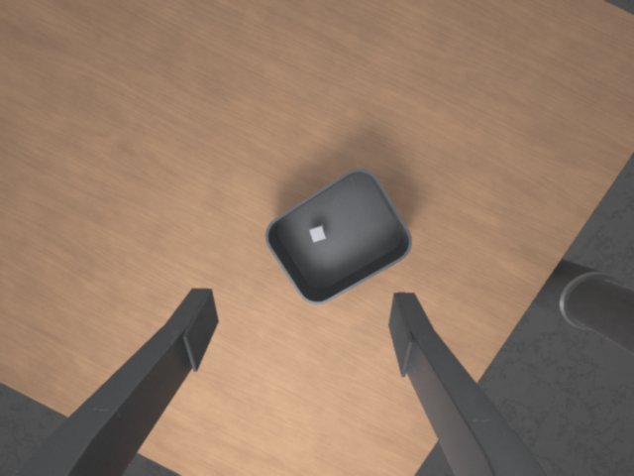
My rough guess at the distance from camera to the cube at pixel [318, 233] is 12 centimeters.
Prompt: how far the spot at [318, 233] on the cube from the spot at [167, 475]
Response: 189.9 centimeters

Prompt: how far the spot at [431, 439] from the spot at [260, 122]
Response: 60.4 centimeters

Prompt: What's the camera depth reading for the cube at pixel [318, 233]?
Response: 44.2 centimeters

